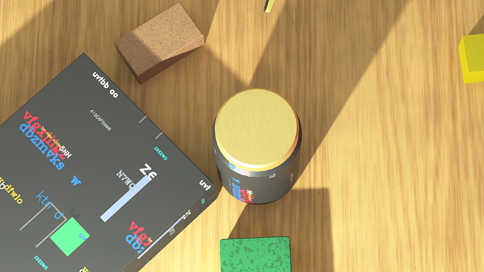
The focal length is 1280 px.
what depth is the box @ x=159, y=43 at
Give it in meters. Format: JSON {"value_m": 1.256}
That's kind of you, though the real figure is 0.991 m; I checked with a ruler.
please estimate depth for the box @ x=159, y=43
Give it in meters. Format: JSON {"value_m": 0.991}
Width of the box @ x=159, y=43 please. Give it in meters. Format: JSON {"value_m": 0.039}
